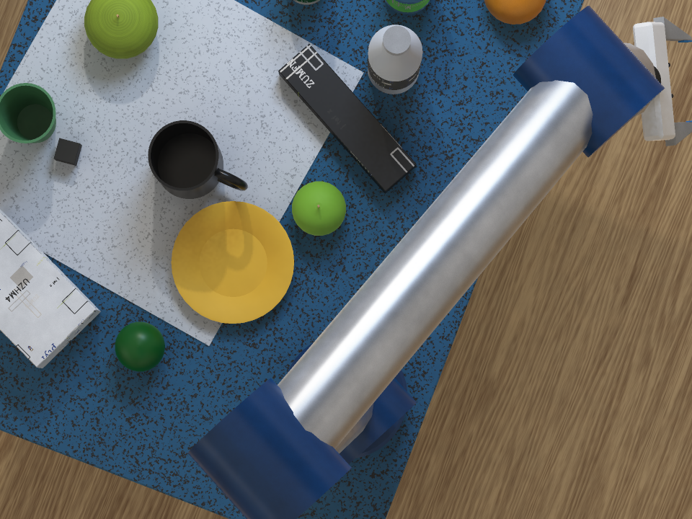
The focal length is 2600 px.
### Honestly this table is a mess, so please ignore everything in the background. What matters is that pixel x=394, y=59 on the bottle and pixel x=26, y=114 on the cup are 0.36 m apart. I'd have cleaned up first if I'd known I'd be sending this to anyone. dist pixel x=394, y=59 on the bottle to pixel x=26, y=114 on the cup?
0.36 m

